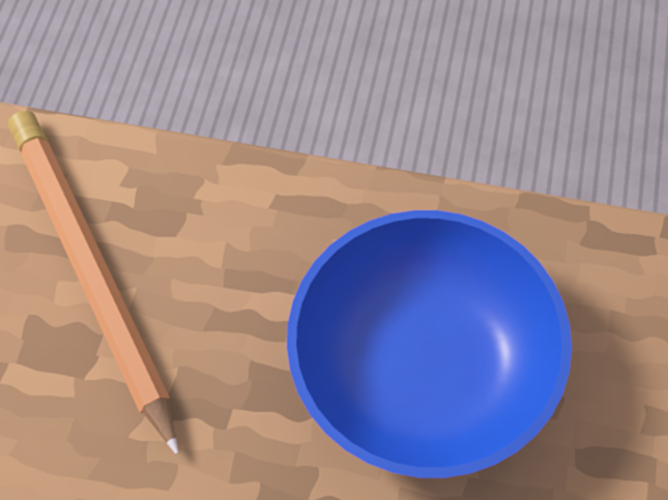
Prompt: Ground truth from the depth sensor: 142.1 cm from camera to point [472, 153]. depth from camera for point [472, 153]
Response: 142.1 cm.

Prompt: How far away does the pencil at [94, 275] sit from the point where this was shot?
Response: 33.6 cm.

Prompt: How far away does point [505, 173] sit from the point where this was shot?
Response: 140.5 cm.

